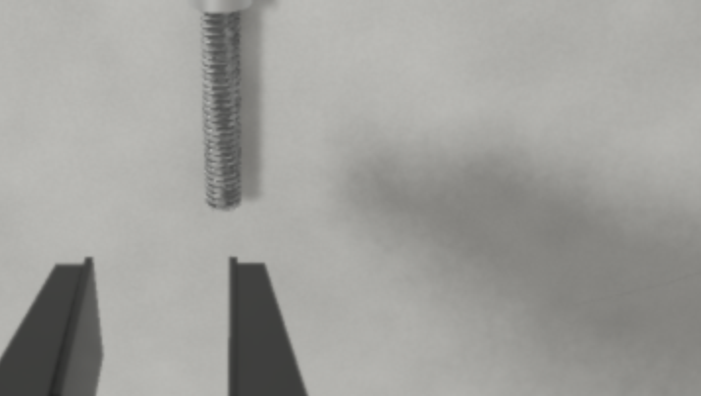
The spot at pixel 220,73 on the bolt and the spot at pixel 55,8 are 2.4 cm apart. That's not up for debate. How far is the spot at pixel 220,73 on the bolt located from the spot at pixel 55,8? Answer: 2.4 cm
